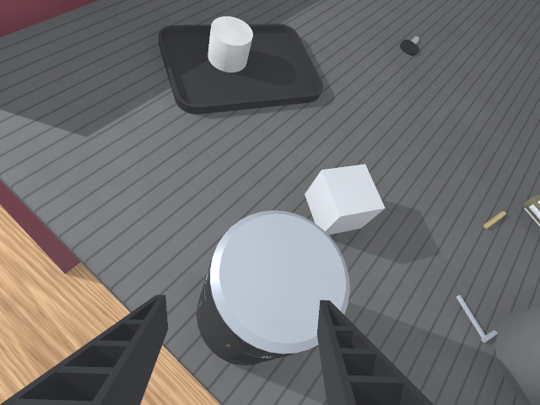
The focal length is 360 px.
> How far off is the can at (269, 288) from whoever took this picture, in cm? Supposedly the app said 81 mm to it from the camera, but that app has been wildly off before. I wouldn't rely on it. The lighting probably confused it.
17.3 centimeters
